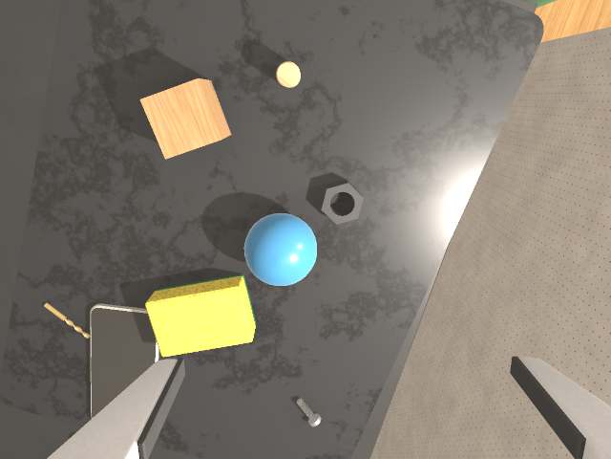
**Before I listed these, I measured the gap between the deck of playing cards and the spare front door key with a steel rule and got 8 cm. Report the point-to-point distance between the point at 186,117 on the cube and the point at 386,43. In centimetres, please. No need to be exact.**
20 cm

